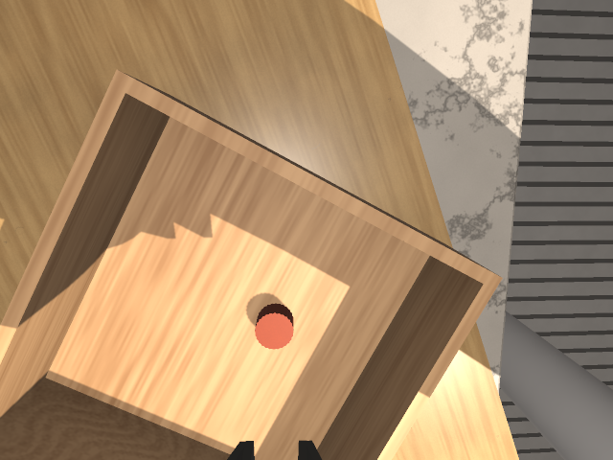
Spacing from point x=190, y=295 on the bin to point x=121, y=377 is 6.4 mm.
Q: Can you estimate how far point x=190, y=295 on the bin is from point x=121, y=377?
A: That 6.4 mm doesn't fit this picture. I'd estimate 6.4 centimetres.
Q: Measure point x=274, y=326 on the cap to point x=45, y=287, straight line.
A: Roughly 10.9 centimetres in a straight line.
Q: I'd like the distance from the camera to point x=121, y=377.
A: It's about 25.5 centimetres away.
